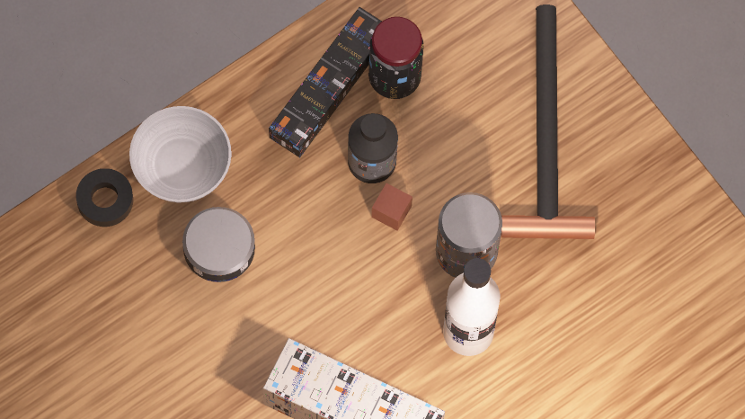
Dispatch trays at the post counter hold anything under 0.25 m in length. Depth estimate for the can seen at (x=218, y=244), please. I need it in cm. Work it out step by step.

Physical span ≈ 8.5 cm
Edges: (182, 244), (254, 244)
Apparent span = 254 - 182 = 72 px
Focal length ≈ 3370 px
Depth = focal length · physical span / apparent span = 3370 · 8.5 / 72 = 397.8 cm
